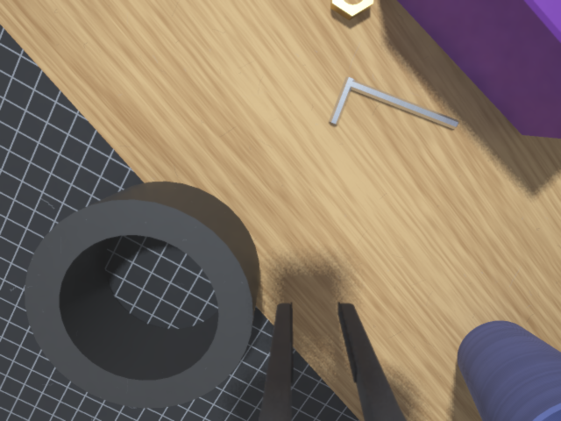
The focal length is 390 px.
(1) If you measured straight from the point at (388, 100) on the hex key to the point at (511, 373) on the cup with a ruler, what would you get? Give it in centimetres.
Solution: around 14.8cm
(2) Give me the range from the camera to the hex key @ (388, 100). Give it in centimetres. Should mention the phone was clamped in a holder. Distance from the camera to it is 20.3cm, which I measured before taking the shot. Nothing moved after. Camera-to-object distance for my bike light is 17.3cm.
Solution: 20.3cm
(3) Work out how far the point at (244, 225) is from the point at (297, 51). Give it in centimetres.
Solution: around 9.8cm
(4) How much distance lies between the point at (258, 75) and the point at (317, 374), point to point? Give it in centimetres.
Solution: around 18.3cm
